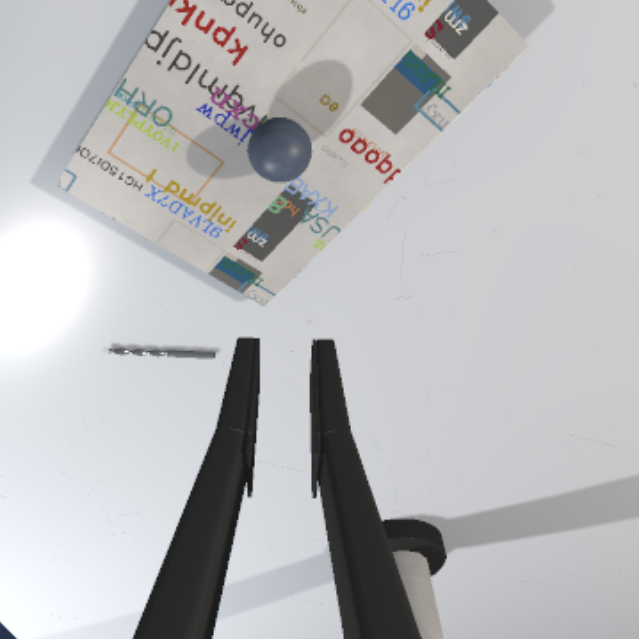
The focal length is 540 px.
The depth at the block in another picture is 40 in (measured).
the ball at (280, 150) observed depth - 9 in.
